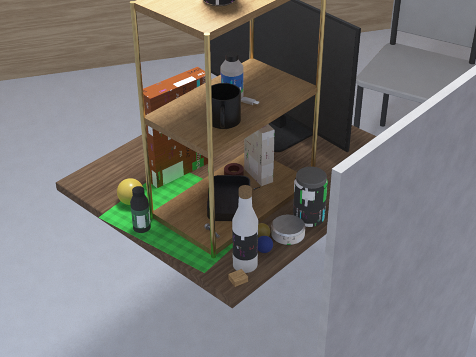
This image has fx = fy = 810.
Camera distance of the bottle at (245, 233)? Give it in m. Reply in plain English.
Along the camera's viewing axis, the bottle at (245, 233) is 1.86 metres out.

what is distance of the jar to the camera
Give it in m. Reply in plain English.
The range from the camera to the jar is 2 metres.

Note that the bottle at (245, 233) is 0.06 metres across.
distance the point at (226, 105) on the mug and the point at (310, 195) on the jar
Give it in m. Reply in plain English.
Between the point at (226, 105) on the mug and the point at (310, 195) on the jar, the distance is 0.35 metres.

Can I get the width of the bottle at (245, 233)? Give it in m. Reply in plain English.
The true width of the bottle at (245, 233) is 0.06 metres.

